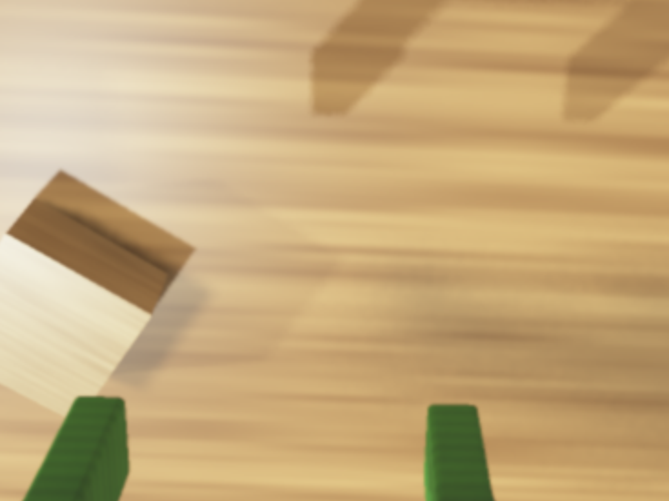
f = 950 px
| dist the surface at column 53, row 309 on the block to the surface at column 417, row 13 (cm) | 8.6 |
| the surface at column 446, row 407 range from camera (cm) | 12.2 |
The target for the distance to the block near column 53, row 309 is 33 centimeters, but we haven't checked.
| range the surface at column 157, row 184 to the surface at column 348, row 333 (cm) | 5 |
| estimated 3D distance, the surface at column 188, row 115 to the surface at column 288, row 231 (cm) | 3 |
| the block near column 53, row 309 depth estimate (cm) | 18 |
